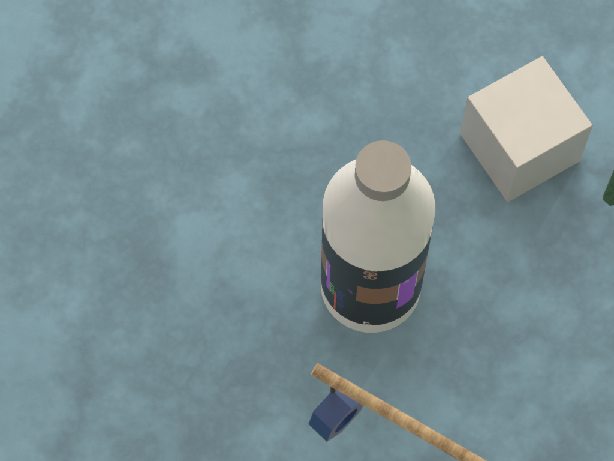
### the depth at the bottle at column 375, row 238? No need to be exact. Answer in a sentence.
The depth at the bottle at column 375, row 238 is 98 cm.

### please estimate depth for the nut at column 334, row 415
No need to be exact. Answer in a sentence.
The camera sees the nut at column 334, row 415 at a depth of 67 cm.

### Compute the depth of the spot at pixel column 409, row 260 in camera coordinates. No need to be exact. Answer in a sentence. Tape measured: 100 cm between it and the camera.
Relative to the camera, the spot at pixel column 409, row 260 sits at a depth of 100 cm.

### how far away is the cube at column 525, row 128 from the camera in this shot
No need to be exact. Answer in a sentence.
Relative to the camera, the cube at column 525, row 128 sits at a depth of 110 cm.

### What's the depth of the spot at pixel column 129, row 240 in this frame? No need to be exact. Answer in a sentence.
Seen from the camera, the spot at pixel column 129, row 240 lies at a depth of 113 cm.

